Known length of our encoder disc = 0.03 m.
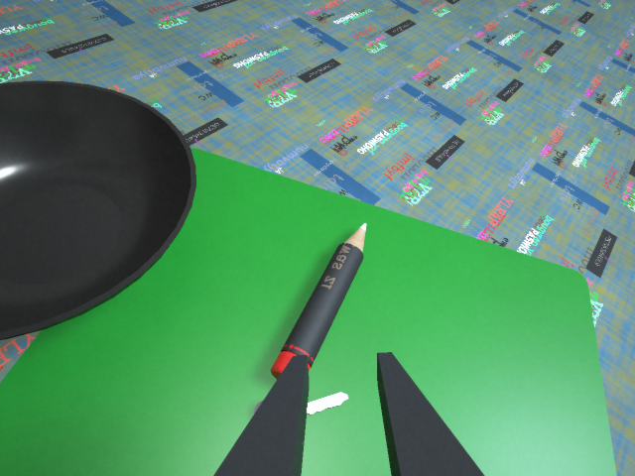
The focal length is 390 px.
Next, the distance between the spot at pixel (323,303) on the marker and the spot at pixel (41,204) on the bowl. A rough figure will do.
0.19 m
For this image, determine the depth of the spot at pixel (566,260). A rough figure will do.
0.29 m
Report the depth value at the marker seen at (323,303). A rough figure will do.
0.22 m
